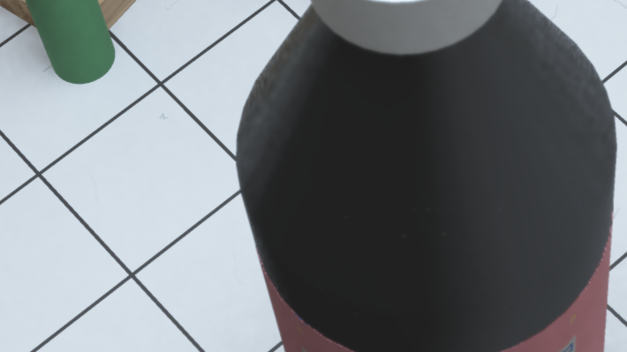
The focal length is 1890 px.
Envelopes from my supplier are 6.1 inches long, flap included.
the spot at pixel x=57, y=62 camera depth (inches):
20
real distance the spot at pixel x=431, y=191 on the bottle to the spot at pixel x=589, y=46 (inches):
8
